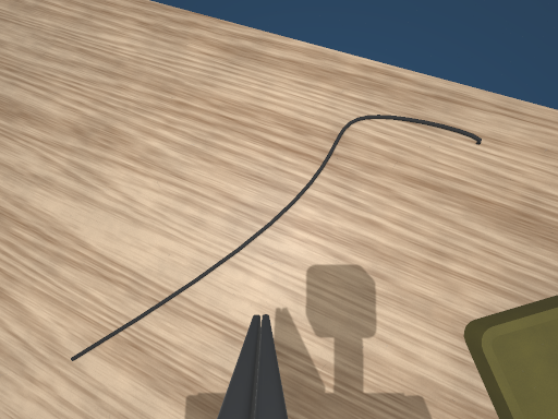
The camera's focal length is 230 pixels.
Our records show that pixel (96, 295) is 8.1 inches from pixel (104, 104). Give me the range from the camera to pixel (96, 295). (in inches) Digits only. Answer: 8.5
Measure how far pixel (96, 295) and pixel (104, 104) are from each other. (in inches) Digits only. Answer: 8.1
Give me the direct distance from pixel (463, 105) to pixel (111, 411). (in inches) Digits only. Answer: 16.6
